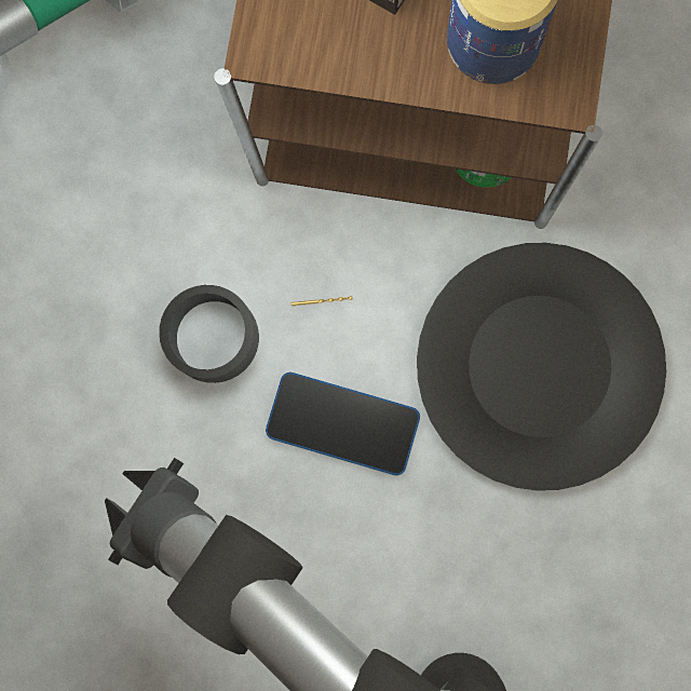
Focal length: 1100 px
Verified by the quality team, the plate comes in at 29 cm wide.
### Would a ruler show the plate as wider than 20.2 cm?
yes

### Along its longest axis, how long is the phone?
about 16.9 cm

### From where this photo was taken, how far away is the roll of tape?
about 127.8 cm

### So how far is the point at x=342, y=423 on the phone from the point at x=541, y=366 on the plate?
about 24.3 cm

